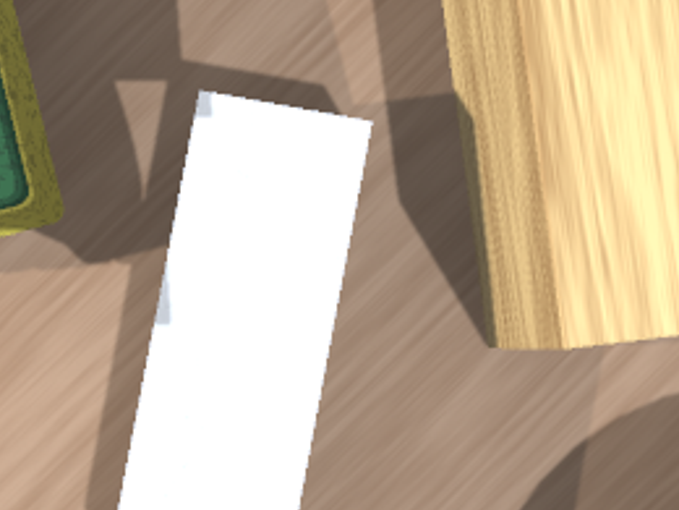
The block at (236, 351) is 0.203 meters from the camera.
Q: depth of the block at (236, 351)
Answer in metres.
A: 0.203 meters
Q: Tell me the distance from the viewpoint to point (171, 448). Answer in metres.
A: 0.2 meters
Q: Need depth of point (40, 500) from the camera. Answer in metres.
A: 0.227 meters
